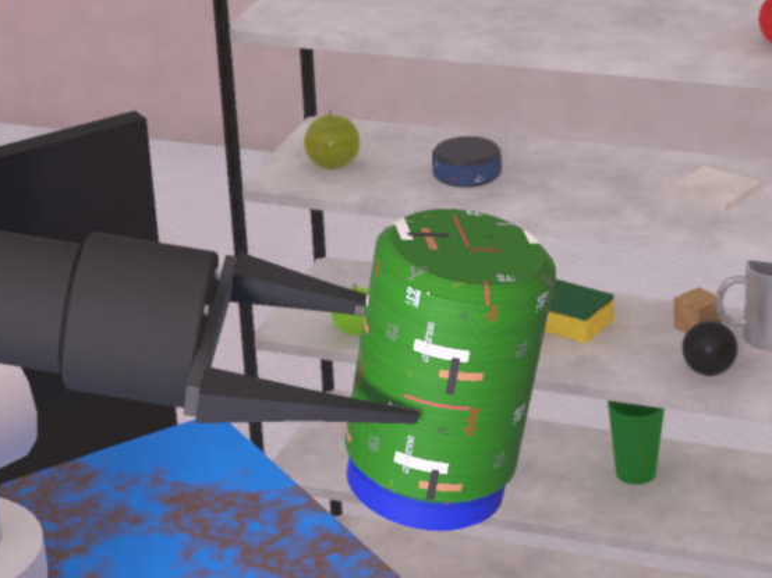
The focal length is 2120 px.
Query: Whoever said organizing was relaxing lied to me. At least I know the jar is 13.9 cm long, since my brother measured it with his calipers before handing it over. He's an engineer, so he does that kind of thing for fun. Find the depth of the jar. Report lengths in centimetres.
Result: About 87.9 cm.
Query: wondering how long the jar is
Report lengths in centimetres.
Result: 13.9 cm.
